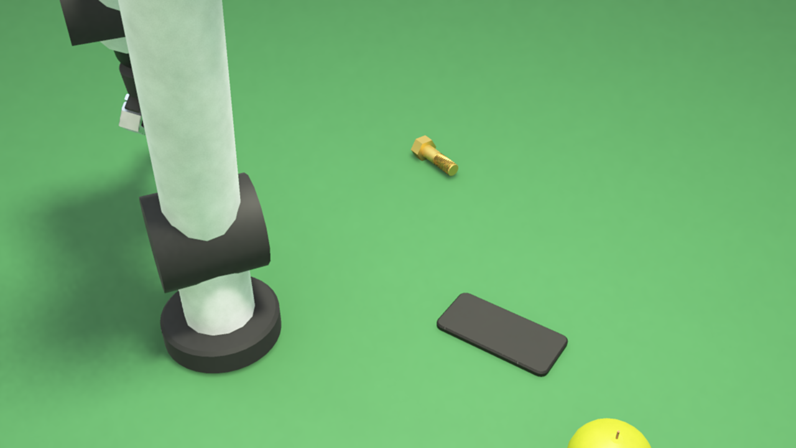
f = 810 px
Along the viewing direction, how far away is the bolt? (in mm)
1200 mm.

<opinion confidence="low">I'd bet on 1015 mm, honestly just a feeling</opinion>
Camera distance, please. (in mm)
1200 mm.

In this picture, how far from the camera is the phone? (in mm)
931 mm.

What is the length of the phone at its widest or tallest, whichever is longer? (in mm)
142 mm.

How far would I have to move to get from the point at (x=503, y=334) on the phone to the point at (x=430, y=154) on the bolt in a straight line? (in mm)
362 mm.

